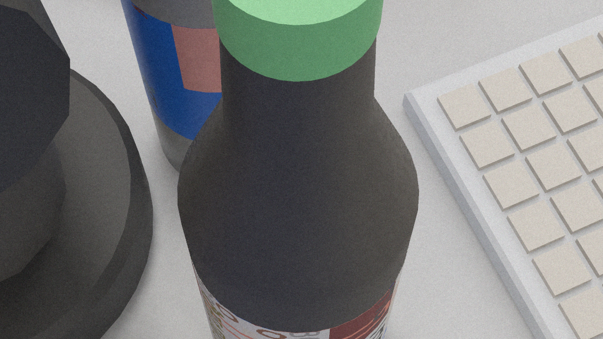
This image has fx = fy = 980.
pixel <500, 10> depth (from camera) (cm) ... 43.4
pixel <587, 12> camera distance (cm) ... 43.4
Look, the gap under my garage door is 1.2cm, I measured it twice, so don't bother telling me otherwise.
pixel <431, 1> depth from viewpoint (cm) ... 43.6
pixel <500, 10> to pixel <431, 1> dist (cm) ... 3.1
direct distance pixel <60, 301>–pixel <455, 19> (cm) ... 21
